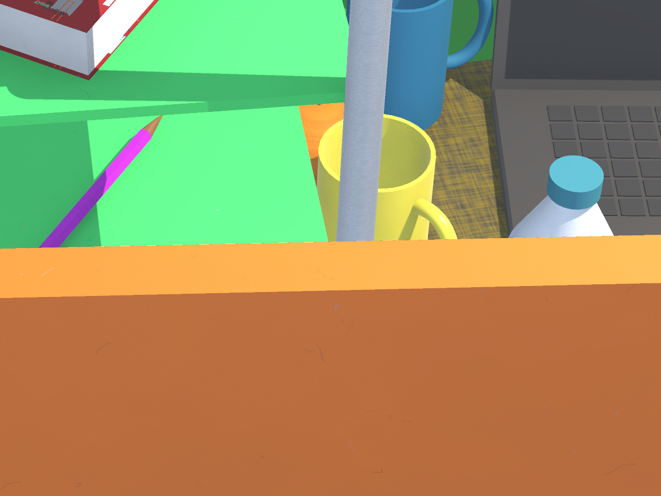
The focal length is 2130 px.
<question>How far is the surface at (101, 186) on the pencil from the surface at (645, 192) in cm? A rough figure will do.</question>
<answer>around 43 centimetres</answer>
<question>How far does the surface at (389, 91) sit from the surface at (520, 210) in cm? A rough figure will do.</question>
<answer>around 12 centimetres</answer>
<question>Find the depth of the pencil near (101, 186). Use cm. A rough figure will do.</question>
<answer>around 117 centimetres</answer>
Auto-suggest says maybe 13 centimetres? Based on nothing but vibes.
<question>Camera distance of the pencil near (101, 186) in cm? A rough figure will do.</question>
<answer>around 117 centimetres</answer>
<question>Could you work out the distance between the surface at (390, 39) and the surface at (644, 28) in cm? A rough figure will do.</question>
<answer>around 19 centimetres</answer>
